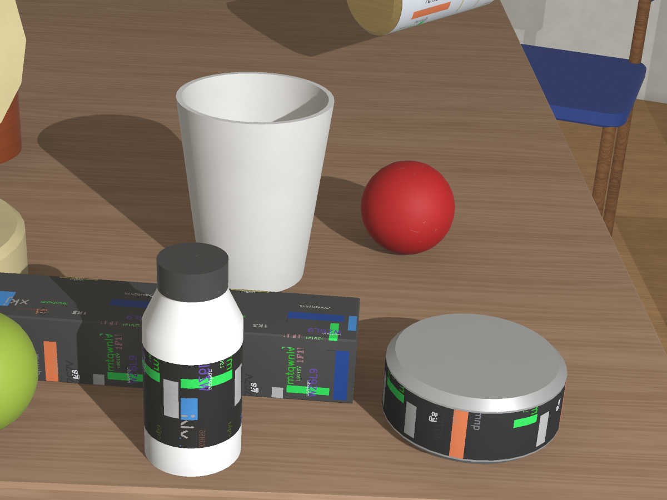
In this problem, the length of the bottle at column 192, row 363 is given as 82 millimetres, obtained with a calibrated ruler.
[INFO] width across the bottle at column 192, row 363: 34 millimetres
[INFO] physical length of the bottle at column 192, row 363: 82 millimetres
